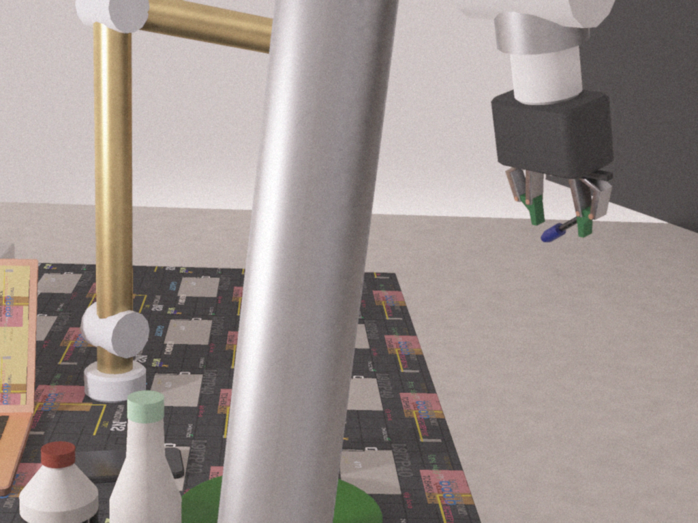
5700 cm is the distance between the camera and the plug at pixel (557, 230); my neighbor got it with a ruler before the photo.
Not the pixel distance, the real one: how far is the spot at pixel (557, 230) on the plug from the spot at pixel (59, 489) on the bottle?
50.8 cm
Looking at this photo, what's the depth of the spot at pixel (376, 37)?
74.7 cm
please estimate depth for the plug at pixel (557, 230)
It looks closer to 109.2 cm, so I'd double-check that 5700 cm.
